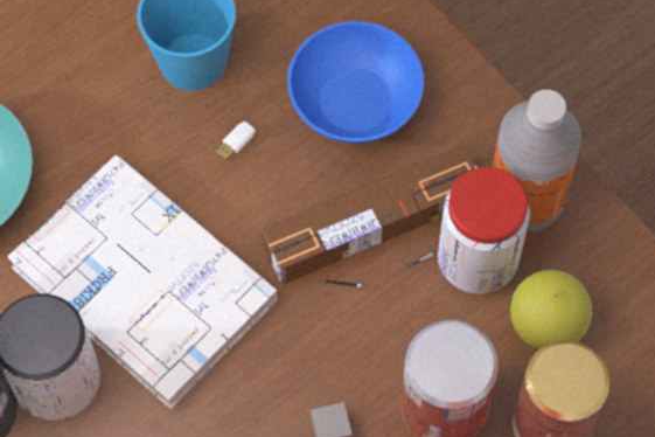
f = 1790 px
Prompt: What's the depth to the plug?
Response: About 1.61 metres

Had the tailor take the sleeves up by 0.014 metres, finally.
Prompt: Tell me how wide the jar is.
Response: About 0.07 metres

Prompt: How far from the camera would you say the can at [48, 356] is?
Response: About 1.42 metres

